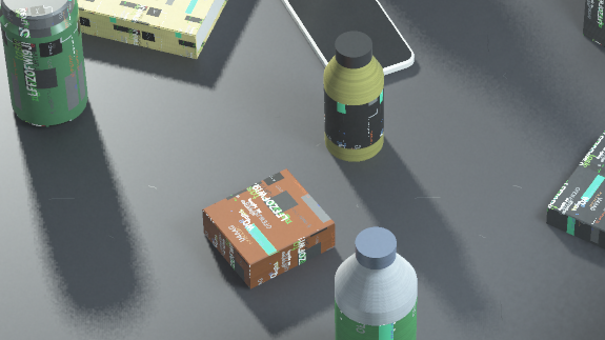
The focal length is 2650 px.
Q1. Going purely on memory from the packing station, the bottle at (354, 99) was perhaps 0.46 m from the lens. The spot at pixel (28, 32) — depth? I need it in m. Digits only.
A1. 2.13

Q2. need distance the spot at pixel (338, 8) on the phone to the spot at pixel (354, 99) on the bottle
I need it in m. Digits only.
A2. 0.19

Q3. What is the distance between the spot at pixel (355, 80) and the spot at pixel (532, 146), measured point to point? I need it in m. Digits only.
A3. 0.17

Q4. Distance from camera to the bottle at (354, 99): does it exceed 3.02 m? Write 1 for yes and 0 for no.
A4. 0

